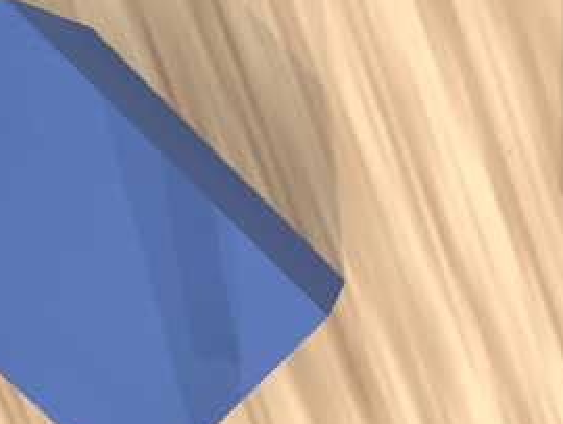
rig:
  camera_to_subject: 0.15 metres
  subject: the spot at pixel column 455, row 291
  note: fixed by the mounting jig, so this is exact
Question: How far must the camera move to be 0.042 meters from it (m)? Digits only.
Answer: 0.108

